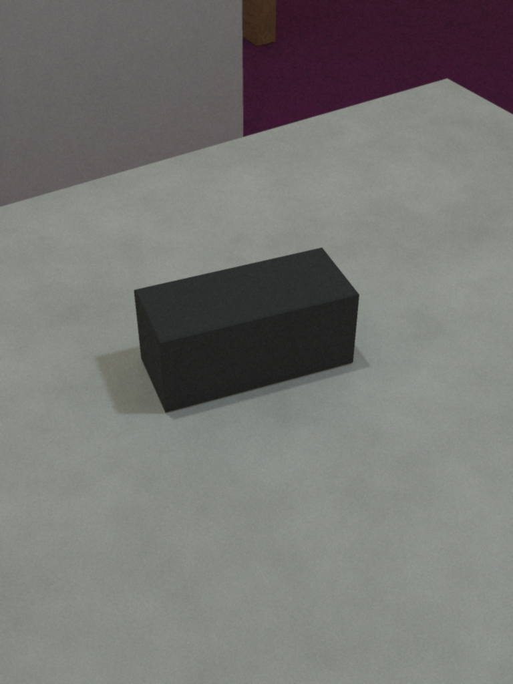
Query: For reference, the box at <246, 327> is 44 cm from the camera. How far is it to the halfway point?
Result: 22 cm
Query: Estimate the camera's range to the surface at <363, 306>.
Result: 52.2 cm
